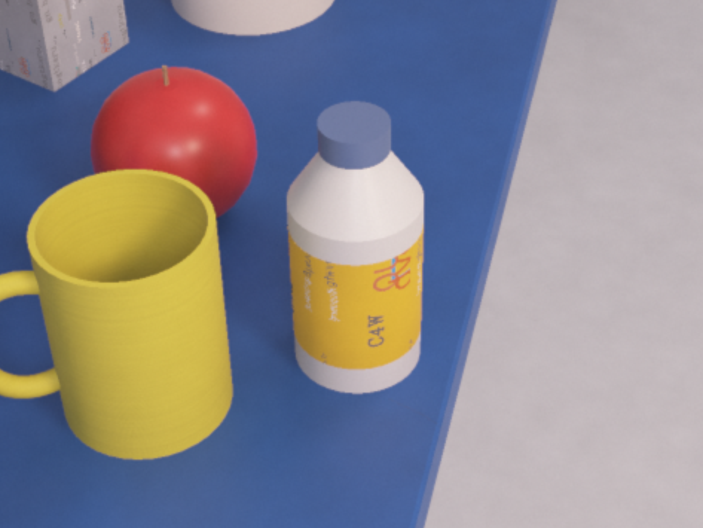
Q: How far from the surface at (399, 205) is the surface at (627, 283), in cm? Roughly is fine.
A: 142 cm.
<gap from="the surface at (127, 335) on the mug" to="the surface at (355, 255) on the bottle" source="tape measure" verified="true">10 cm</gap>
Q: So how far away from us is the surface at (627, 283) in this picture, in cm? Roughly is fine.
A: 195 cm.
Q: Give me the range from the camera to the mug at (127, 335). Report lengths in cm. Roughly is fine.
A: 55 cm.
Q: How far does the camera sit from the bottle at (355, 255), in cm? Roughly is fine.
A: 57 cm.
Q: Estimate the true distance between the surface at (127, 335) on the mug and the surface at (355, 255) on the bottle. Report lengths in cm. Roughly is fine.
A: 10 cm.
